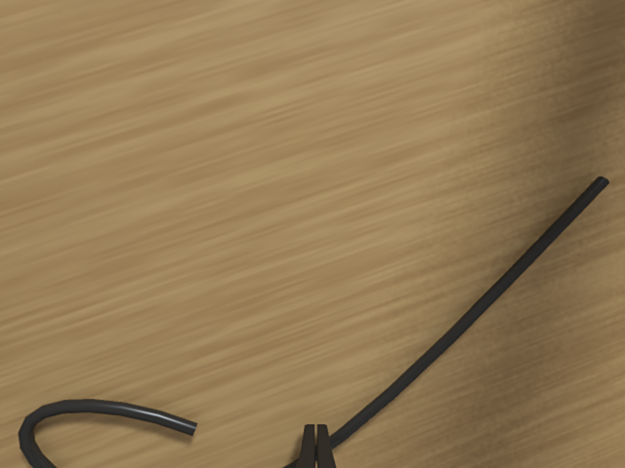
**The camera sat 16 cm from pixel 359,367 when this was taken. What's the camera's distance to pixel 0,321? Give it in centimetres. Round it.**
14

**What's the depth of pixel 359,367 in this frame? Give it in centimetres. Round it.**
16

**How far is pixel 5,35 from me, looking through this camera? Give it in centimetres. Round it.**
13

